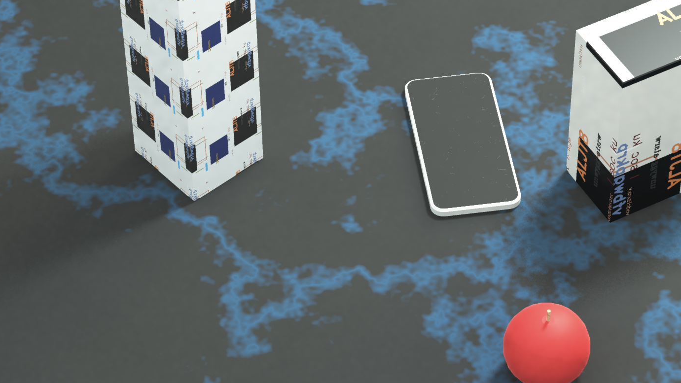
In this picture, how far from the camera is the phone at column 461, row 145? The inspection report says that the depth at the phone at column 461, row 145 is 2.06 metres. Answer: It's 2.06 metres.
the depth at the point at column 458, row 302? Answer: The depth is 1.96 metres.
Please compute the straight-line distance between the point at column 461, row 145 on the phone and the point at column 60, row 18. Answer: 0.36 metres
